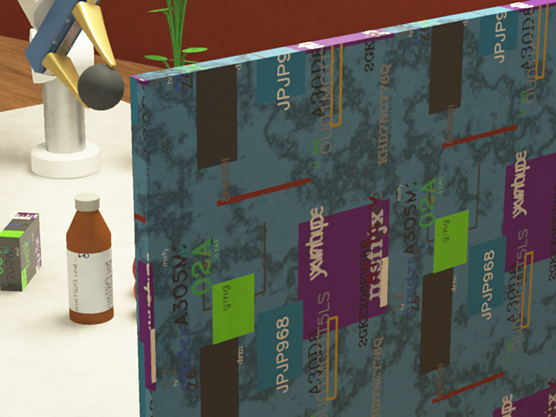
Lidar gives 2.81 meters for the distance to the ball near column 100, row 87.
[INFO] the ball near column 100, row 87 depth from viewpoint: 2.81 meters
